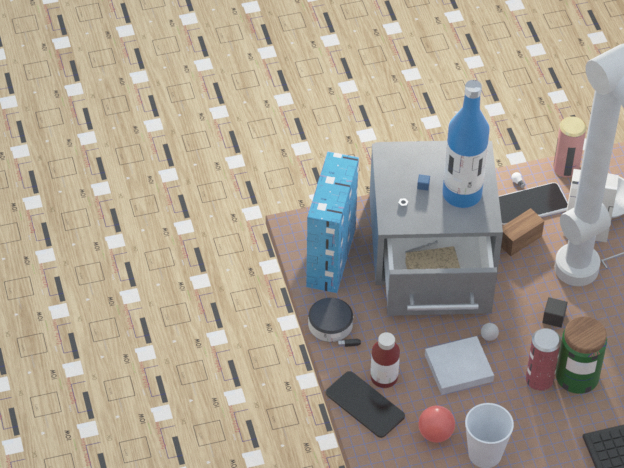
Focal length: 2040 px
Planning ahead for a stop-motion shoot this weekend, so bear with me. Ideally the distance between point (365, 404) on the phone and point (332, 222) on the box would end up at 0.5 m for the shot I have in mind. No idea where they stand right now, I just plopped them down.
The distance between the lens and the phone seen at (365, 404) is 3.8 m.
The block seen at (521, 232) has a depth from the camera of 4 m.
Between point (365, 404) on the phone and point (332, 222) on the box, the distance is 0.3 m.
